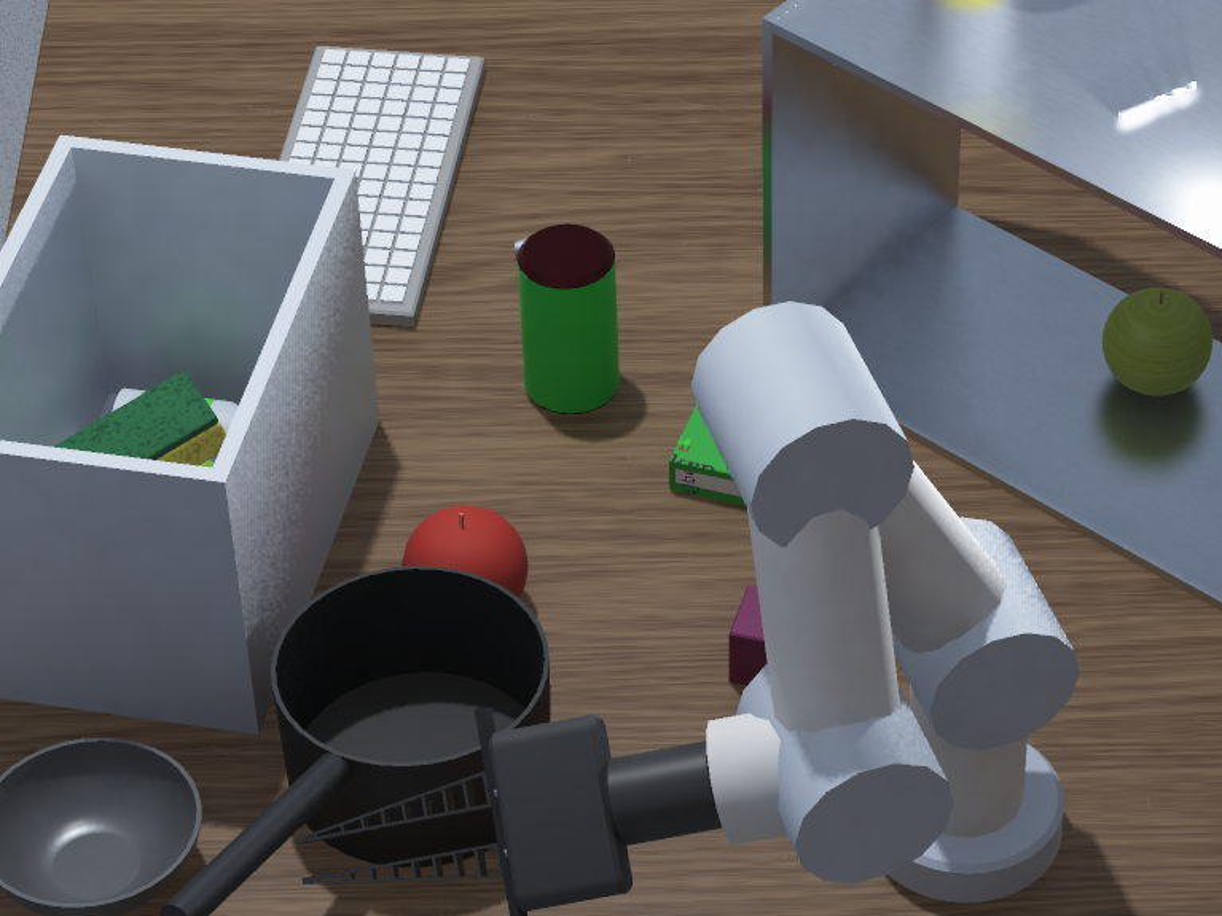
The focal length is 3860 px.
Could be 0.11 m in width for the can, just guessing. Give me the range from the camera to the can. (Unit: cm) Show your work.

Real span ≈ 6.5 cm
Endpoints: (521, 321), (617, 317)
Span in the image = √((617 − 521)² + (321 − 317)²) = 96 px
Depth = focal length × real span ÷ span in the image = 3860 × 6.5 ÷ 96 = 261.4 cm
